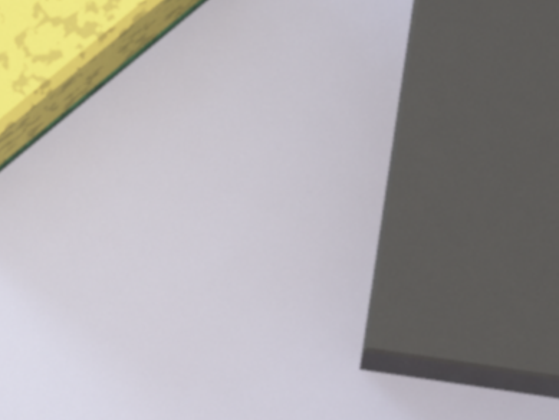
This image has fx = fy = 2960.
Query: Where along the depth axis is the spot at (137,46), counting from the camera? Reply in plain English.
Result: 609 millimetres, roughly.
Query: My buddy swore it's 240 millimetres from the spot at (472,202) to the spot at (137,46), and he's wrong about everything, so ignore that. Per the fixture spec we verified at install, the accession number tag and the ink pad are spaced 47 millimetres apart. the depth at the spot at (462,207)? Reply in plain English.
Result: Depth: 571 millimetres.
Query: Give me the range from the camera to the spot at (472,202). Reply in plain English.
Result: It's roughly 572 millimetres from the lens.
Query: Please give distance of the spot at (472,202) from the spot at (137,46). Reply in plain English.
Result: About 83 millimetres, straight-line.
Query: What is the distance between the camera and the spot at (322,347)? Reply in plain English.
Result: I'd estimate 612 millimetres.
